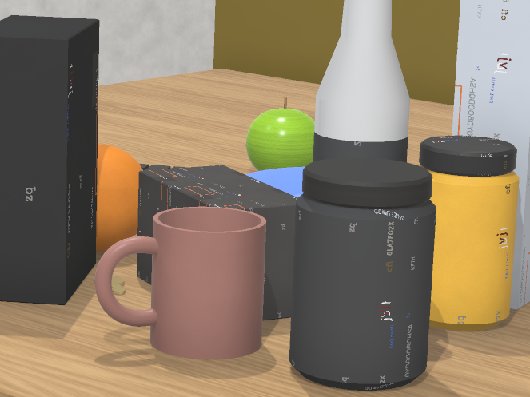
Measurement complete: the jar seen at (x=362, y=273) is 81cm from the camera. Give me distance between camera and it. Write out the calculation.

Distance ≈ 81.0 cm (as stated)
There's nothing to calculate: the depth is 81.0 cm.
